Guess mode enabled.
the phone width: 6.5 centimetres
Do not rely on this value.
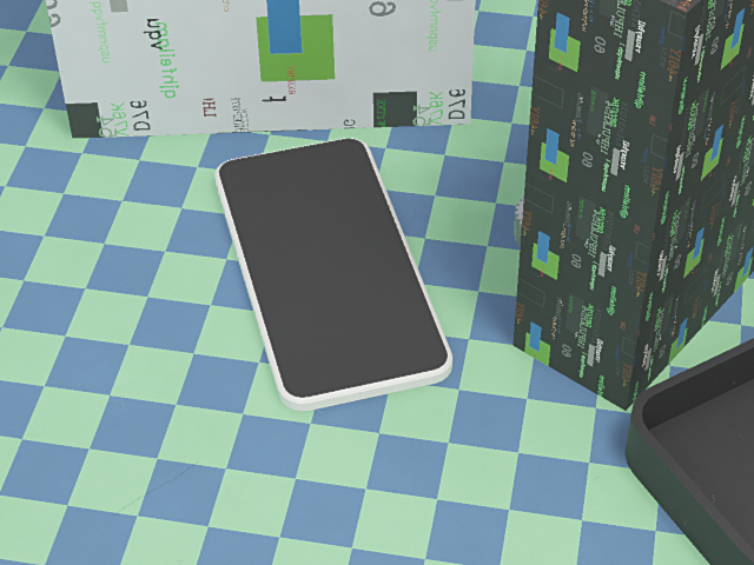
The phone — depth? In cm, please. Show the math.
True span ≈ 7.8 cm
Endpoints: (250, 296), (409, 248)
Span in the image = √((409 − 250)² + (296 − 248)²) = 166 px
Focal length ≈ 1670 px
Depth = focal length × true span ÷ span in the image = 1670 × 7.8 ÷ 166 = 78.5 cm
